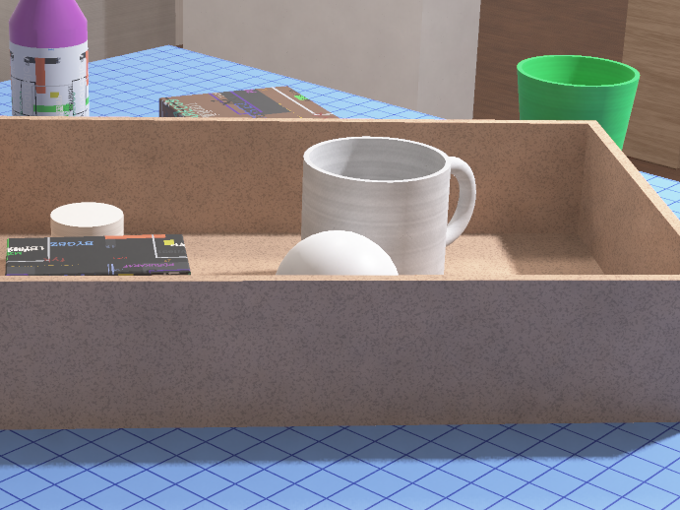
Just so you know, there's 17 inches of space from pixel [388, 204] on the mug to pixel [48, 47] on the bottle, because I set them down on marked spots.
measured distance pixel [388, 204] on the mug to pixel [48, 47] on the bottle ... 17 inches
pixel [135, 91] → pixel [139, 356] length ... 27.6 inches
